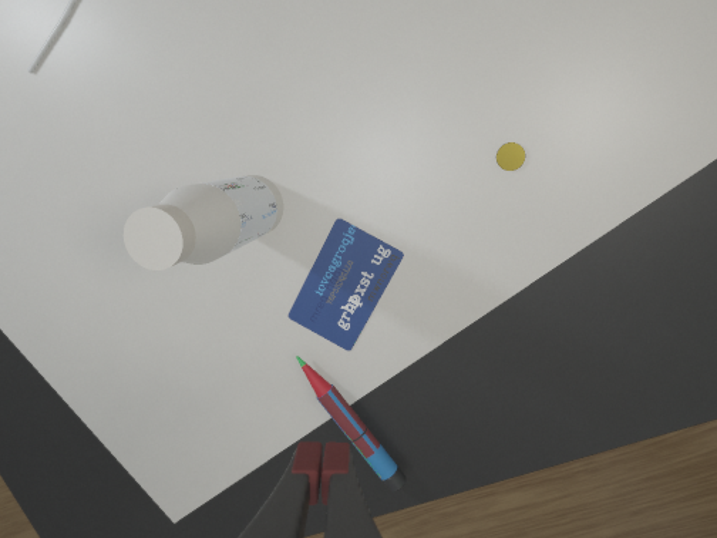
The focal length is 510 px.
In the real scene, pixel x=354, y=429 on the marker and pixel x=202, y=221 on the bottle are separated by 20.2 cm, point to point.
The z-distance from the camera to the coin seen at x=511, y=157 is 32.6 cm.
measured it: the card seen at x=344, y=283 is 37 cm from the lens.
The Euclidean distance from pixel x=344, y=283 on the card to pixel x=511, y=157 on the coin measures 14.3 cm.
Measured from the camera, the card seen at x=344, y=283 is 37 cm away.
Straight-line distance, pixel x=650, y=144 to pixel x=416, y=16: 16.7 cm.
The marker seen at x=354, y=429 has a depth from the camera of 38.1 cm.
